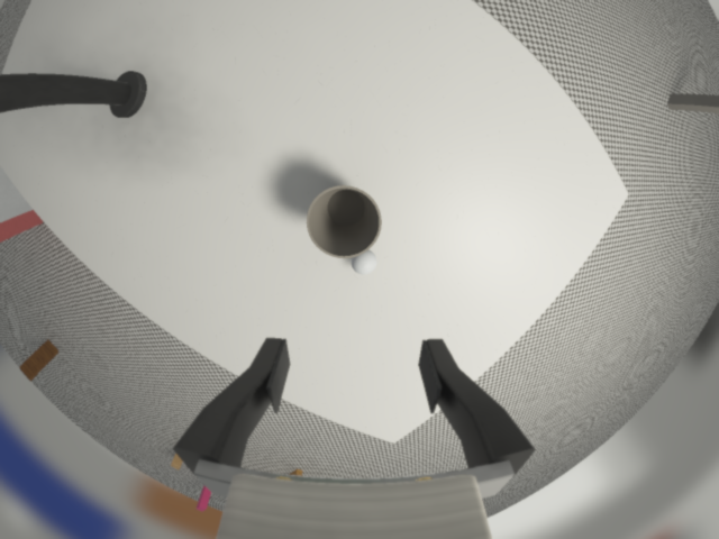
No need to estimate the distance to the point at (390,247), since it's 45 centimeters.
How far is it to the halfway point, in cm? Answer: 22.5 centimeters
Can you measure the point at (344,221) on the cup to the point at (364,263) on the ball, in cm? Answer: 7.2 centimeters
